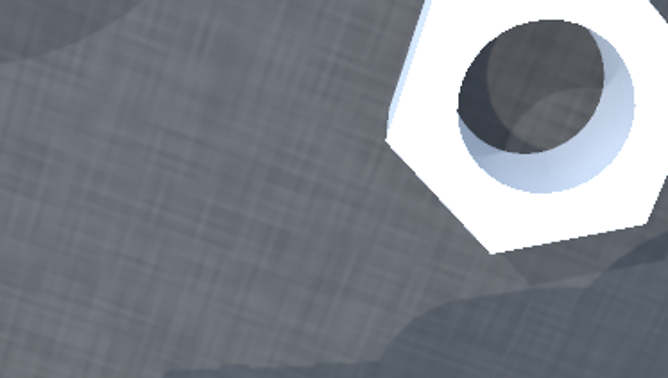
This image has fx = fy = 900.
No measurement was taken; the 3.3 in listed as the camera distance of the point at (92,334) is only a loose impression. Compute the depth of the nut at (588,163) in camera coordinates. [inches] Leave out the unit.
5
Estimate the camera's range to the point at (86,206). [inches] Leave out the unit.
5.9
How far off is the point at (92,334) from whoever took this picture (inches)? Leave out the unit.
6.2
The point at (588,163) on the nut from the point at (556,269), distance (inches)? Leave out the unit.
1.1
